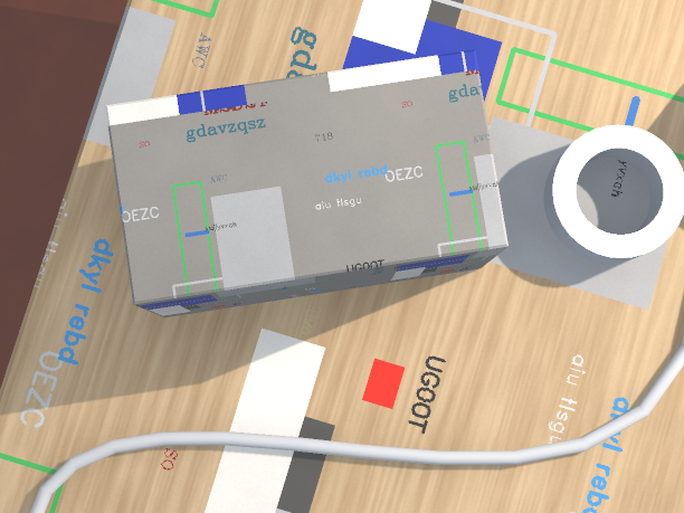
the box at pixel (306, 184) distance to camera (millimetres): 399
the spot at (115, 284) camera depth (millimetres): 473
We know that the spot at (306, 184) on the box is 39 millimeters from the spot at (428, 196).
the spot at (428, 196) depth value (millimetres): 400
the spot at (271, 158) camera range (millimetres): 401
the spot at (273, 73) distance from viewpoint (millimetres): 484
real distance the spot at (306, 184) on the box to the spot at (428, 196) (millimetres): 39
